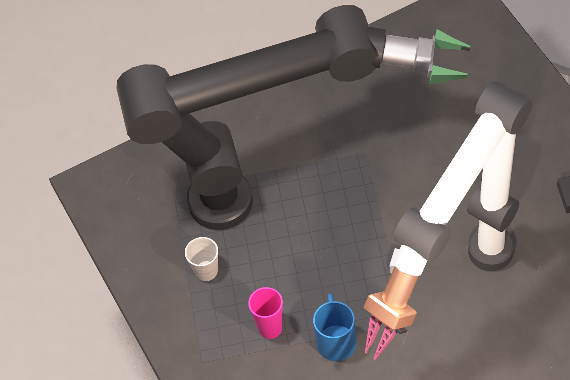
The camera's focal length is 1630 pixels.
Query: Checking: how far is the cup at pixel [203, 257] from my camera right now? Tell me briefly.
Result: About 3.33 metres from the camera.
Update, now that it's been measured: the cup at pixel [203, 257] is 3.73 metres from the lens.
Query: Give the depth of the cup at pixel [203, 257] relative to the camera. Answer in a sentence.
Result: The camera is 3.73 metres from the cup at pixel [203, 257].
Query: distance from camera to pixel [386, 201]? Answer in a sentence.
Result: The depth is 3.79 metres.
